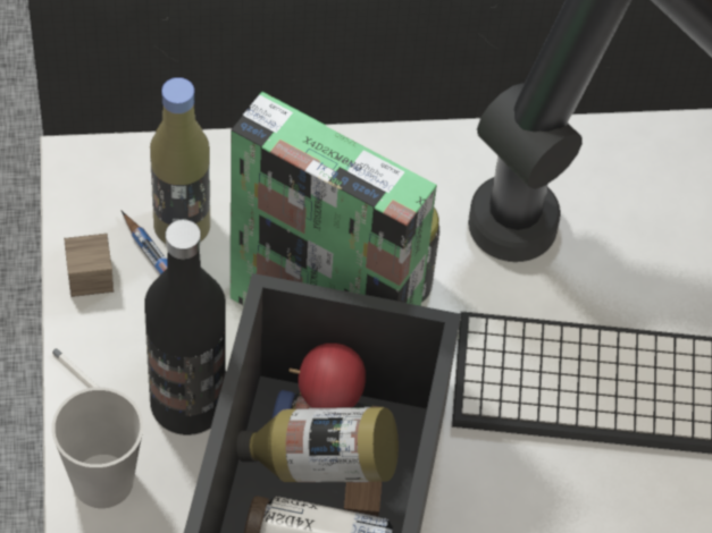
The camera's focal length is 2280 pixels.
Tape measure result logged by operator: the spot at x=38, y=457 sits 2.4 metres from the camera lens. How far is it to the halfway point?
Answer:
1.2 metres
